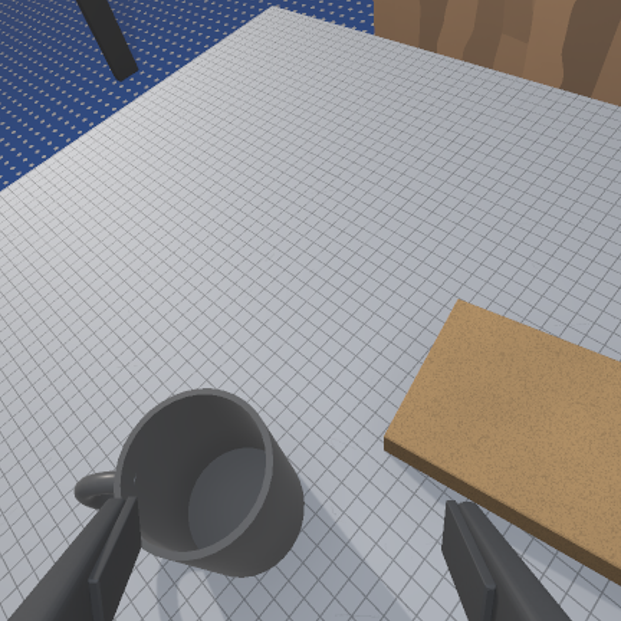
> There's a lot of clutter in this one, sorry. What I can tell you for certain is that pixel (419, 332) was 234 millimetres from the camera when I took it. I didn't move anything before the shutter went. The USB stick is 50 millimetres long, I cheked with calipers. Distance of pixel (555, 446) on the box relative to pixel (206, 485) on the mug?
around 138 millimetres
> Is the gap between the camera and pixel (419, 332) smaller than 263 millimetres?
yep
